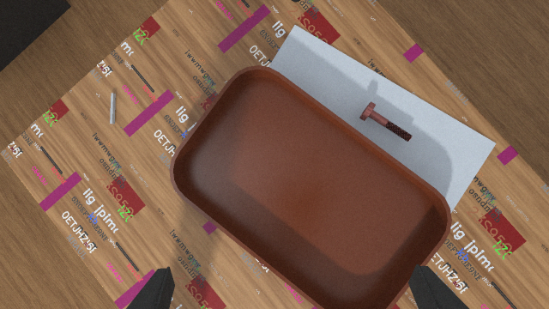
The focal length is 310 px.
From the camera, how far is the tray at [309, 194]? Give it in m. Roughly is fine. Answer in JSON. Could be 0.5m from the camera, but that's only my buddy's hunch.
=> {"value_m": 0.4}
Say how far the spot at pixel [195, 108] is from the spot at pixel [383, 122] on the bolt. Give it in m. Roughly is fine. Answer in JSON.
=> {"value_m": 0.24}
